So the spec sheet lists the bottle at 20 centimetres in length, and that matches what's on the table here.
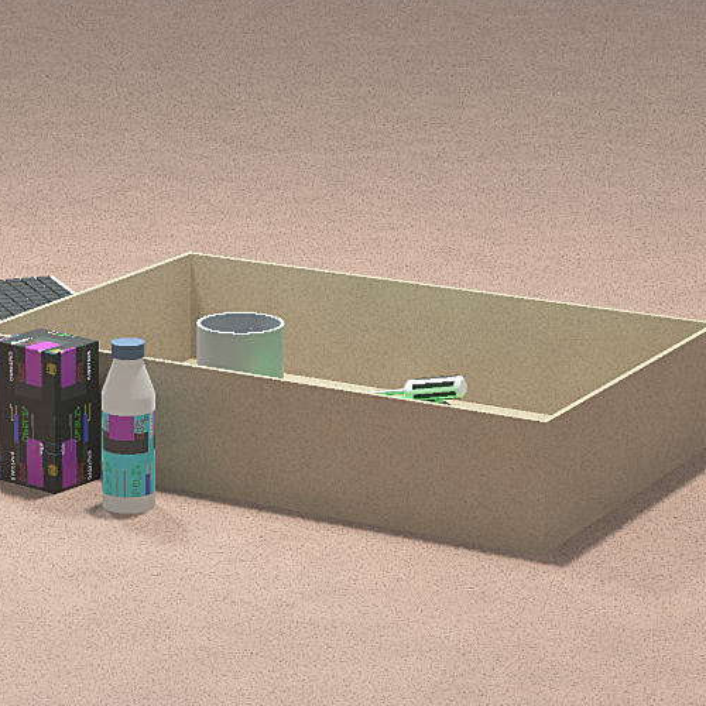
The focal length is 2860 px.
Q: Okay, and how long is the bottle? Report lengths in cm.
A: 20 centimetres end to end.
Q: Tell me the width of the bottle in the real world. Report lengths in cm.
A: 6 centimetres
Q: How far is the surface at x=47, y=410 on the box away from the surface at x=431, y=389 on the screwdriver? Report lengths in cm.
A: It comes to 51 centimetres.
